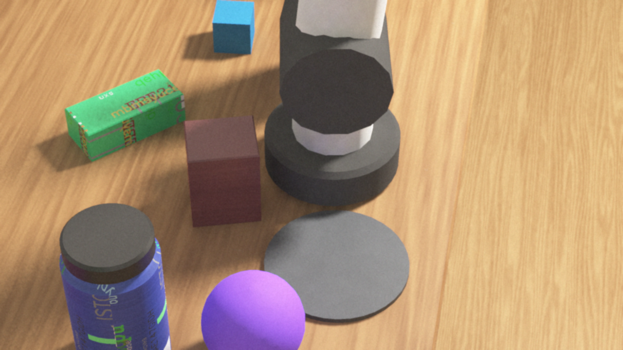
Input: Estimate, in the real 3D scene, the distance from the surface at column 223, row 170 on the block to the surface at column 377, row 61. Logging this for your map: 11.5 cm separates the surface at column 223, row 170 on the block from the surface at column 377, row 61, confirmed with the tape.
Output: A string stretched from the surface at column 223, row 170 on the block to the surface at column 377, row 61 would measure 11.5 cm.
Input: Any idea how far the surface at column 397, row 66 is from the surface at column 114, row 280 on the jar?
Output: The surface at column 114, row 280 on the jar and the surface at column 397, row 66 are 34.1 cm apart.
